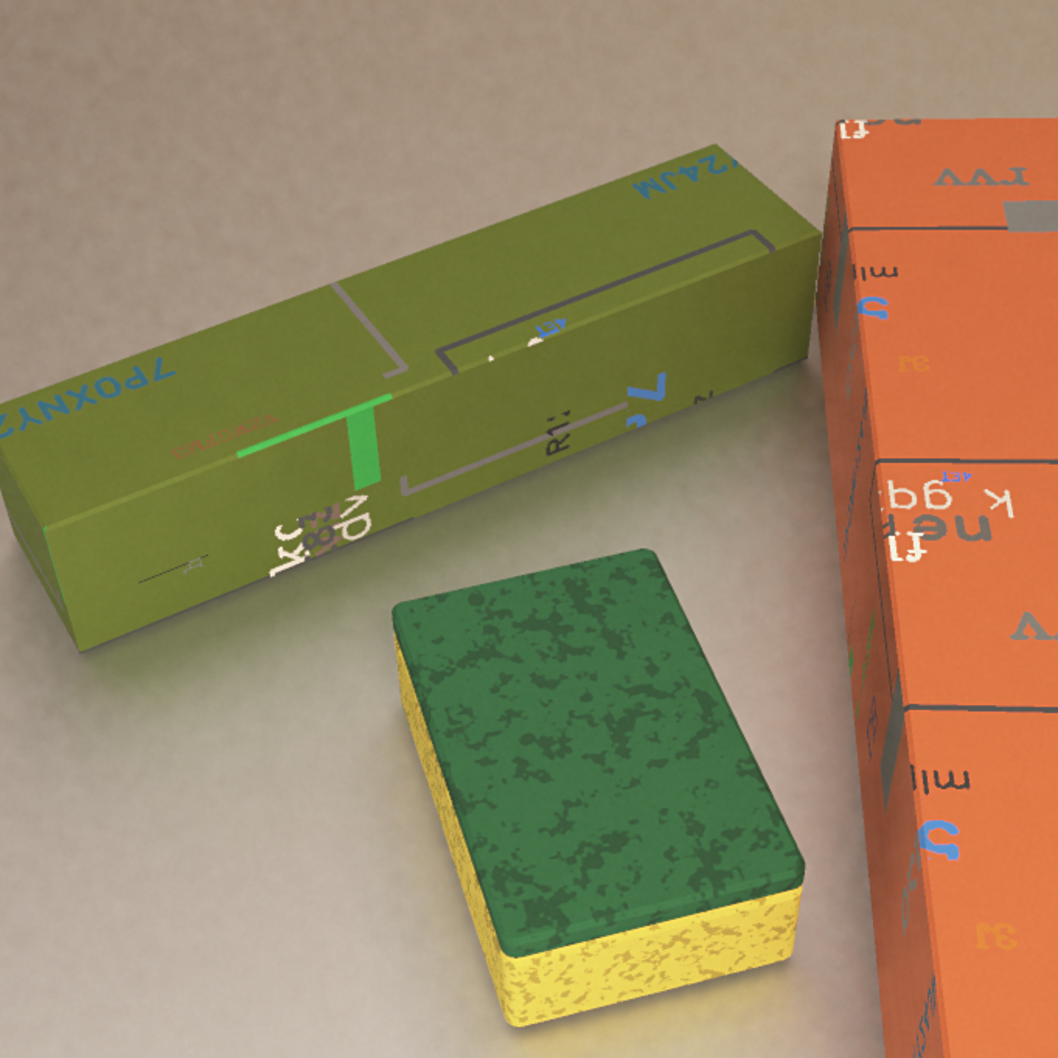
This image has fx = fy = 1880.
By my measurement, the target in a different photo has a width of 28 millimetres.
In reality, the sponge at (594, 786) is 60 millimetres wide.
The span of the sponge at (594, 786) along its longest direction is 91 millimetres.
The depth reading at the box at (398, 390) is 418 millimetres.
